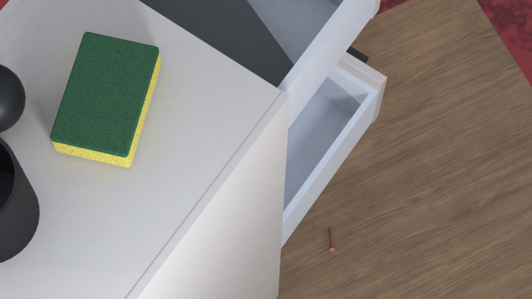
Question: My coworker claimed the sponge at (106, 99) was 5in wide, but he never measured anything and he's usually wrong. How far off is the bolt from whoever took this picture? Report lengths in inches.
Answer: 62.1

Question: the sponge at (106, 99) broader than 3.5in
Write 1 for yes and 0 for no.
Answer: 0

